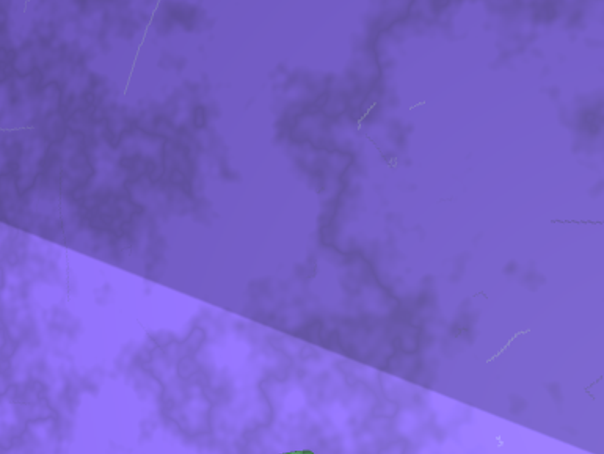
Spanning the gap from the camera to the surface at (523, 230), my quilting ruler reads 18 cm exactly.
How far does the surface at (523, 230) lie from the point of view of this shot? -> 18 cm
